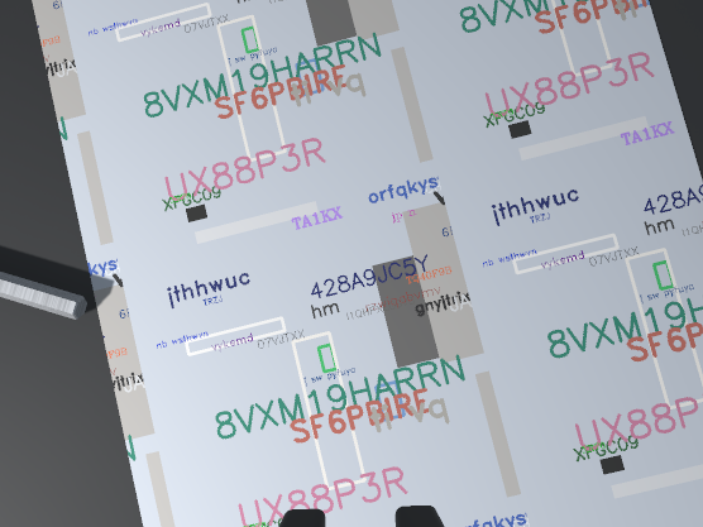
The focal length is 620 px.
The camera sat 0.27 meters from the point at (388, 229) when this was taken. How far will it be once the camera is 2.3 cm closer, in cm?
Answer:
24.7
